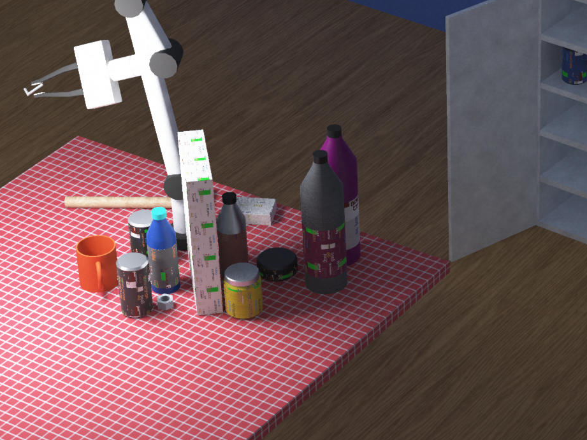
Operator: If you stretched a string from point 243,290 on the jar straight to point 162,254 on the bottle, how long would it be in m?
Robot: 0.2 m
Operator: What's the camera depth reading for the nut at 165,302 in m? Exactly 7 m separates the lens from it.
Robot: 7 m
